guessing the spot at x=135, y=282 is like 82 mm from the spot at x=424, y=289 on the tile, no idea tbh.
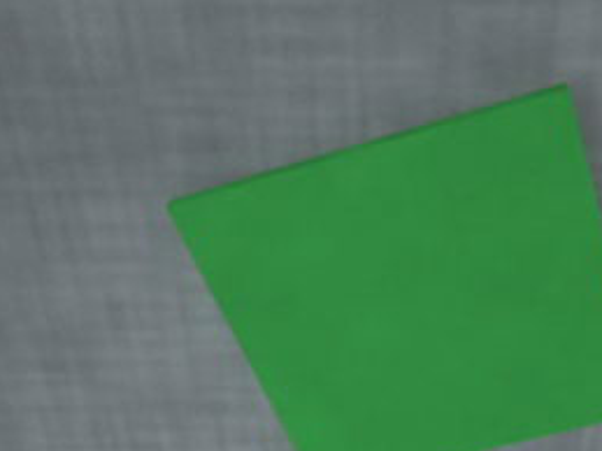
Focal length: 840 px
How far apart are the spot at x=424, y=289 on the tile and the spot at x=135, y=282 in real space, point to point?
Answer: 78 mm
